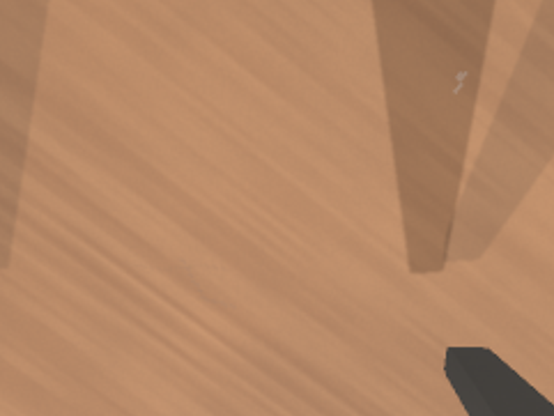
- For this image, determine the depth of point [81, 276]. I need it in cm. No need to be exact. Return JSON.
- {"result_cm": 13}
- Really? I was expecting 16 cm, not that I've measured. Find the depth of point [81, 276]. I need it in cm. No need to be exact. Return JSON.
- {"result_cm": 13}
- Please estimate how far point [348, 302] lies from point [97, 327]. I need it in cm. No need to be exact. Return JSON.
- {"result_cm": 5}
